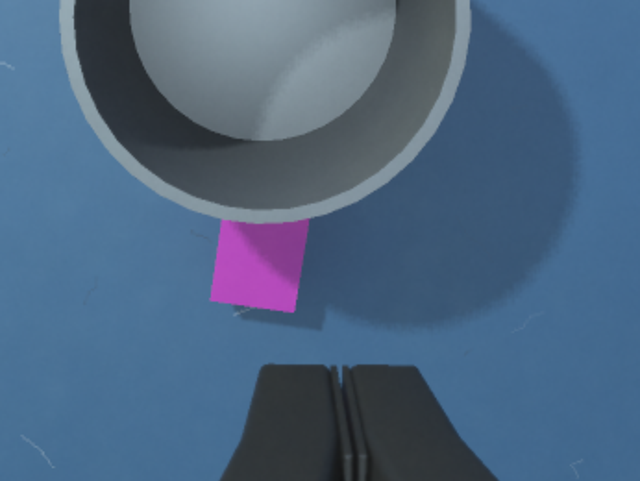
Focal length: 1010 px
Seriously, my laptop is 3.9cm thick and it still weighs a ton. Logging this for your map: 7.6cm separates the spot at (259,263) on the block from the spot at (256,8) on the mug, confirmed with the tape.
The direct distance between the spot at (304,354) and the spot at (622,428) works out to 10.8cm.
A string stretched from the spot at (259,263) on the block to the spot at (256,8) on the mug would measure 7.6cm.
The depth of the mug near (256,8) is 29.7cm.
